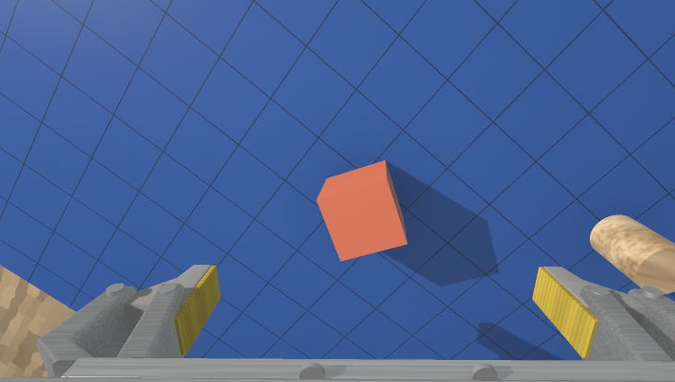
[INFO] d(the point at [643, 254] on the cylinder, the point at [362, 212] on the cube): 12 cm
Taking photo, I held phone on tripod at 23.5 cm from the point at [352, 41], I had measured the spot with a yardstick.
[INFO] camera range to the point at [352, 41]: 23.5 cm
